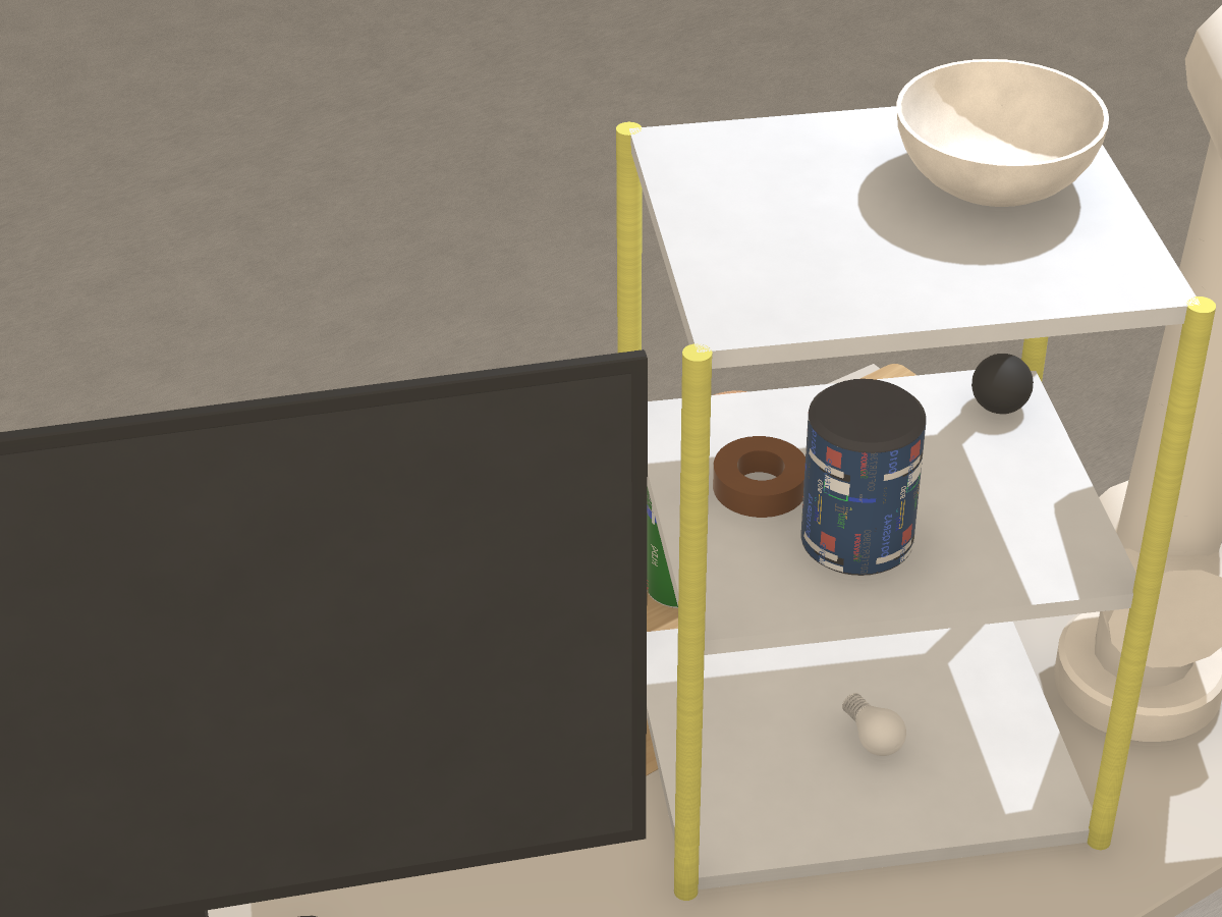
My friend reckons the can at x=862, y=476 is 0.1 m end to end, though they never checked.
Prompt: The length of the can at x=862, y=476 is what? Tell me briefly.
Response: Around 0.13 m, longest side.

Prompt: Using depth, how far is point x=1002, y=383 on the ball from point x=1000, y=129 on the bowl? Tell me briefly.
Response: Just about 0.2 m.

